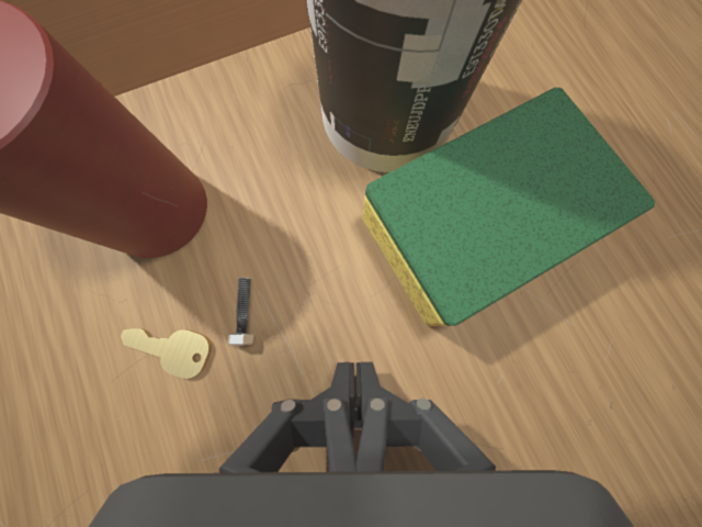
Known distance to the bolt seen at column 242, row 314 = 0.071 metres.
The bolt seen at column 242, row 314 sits 0.071 metres from the camera.
